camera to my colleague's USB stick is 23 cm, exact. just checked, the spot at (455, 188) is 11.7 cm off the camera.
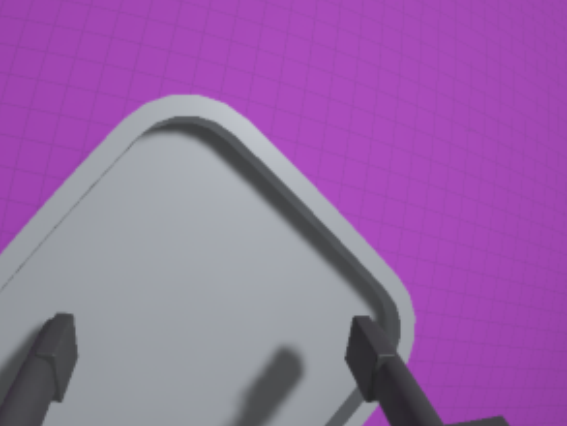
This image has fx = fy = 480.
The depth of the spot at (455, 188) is 11.7 cm.
